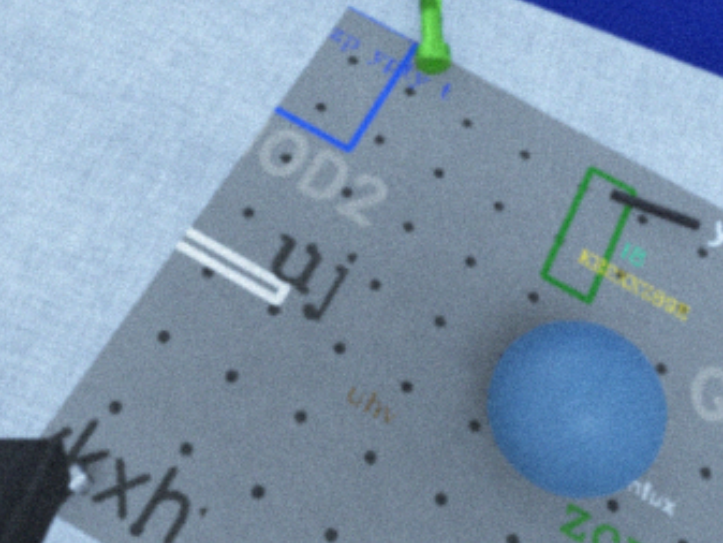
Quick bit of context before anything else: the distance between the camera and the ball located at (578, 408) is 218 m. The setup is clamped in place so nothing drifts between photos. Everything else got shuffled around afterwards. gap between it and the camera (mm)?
218 m can't be right. It looks like about 218 mm.
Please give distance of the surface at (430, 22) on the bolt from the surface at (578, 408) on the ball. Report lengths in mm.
about 175 mm
